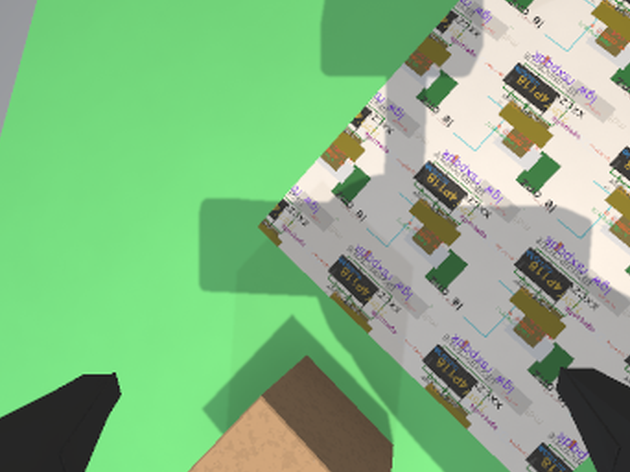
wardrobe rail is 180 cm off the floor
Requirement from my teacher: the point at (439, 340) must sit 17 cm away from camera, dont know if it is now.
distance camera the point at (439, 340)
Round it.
24 cm
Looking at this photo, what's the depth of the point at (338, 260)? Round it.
25 cm
